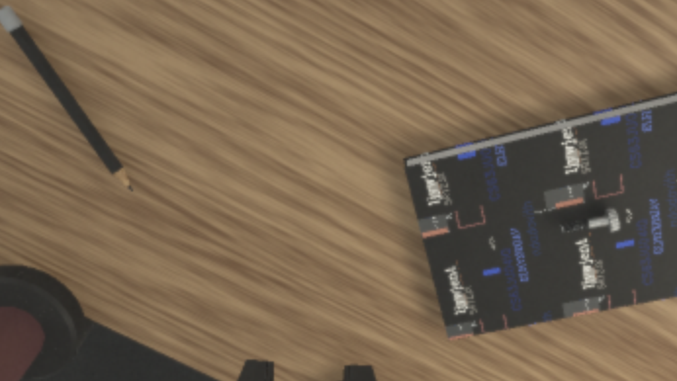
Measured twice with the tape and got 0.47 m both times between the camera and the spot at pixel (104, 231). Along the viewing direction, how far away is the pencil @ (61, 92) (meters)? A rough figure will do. Roughly 0.42 m.
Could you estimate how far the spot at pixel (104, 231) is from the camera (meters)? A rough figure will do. 0.47 m.
